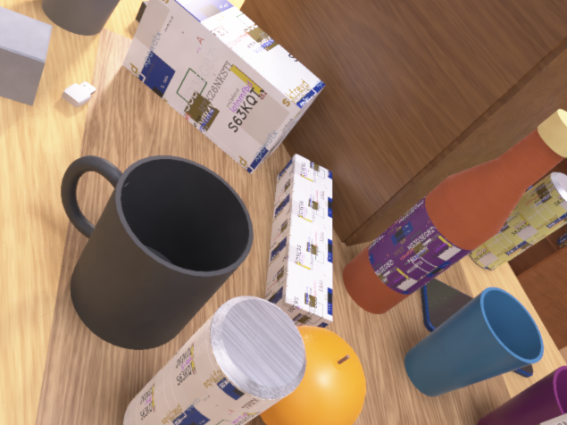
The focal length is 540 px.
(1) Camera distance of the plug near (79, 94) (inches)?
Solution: roughly 18.4 inches
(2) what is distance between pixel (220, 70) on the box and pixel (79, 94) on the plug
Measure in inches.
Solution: roughly 5 inches
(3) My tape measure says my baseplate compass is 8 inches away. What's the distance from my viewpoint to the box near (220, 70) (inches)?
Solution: roughly 19.4 inches
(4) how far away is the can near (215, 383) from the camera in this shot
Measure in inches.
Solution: roughly 9.6 inches
